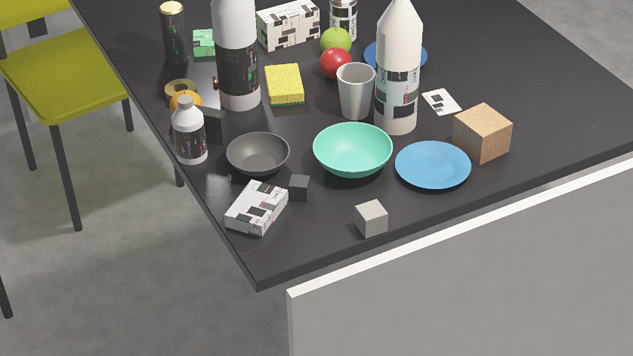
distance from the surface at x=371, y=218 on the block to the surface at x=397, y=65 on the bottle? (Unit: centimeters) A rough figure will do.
33
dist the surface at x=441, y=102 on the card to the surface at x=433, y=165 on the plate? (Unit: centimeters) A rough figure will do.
22
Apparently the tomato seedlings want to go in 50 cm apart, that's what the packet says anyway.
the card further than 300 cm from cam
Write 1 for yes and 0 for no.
0
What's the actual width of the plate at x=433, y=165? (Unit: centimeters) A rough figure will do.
15
